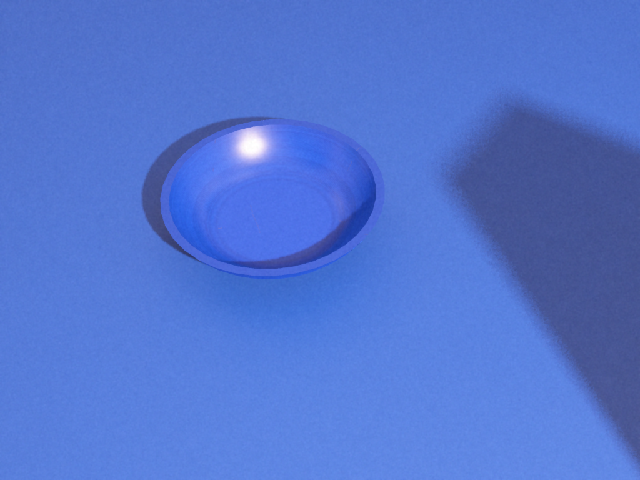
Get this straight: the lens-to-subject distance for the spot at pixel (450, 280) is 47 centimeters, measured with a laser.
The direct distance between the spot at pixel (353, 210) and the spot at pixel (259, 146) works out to 6 centimeters.
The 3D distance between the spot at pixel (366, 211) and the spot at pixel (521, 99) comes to 12.8 centimeters.
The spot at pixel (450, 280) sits 47 centimeters from the camera.
